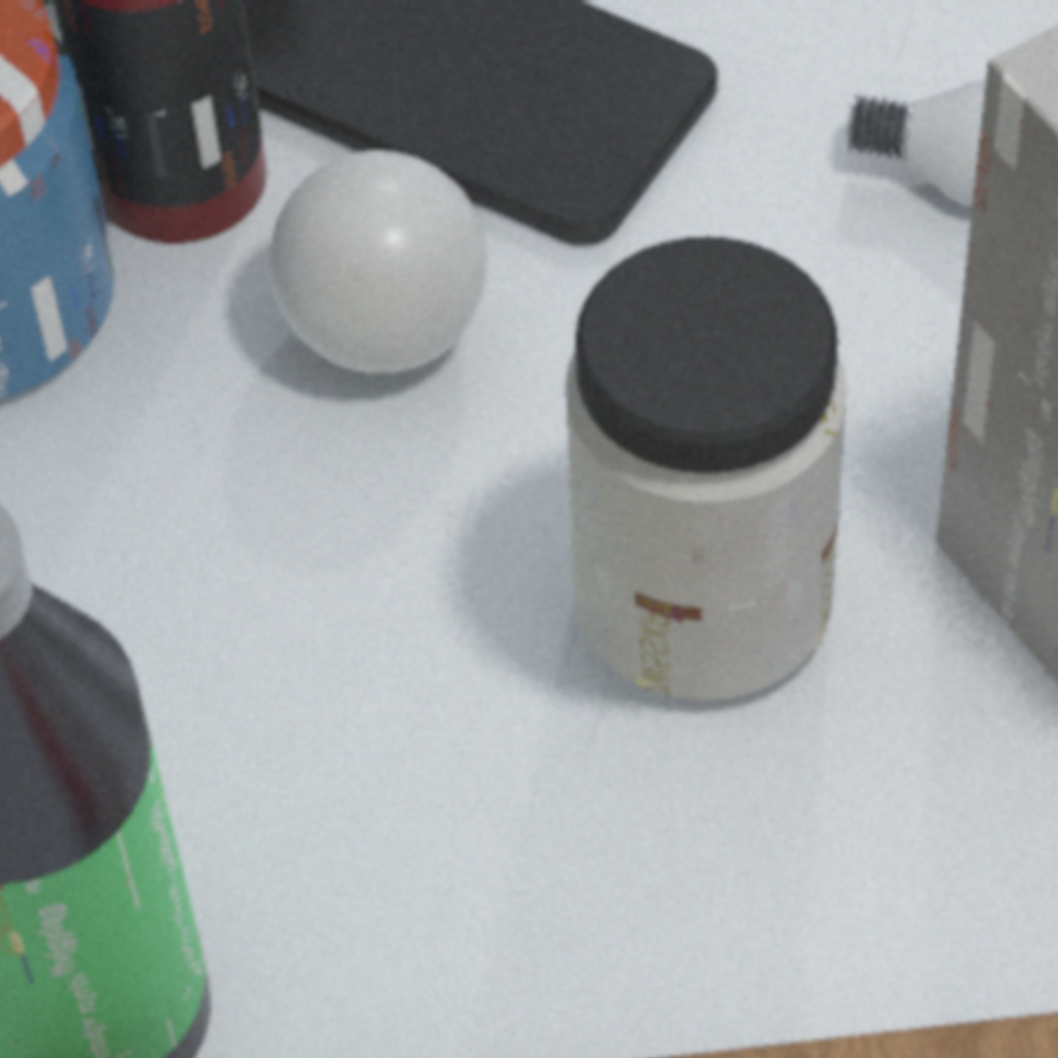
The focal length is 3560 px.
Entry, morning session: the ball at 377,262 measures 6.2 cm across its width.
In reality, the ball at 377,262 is 6.2 cm wide.
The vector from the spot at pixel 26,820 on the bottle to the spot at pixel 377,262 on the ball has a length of 26.8 cm.
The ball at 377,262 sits 101.9 cm from the camera.
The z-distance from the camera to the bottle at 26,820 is 81.6 cm.
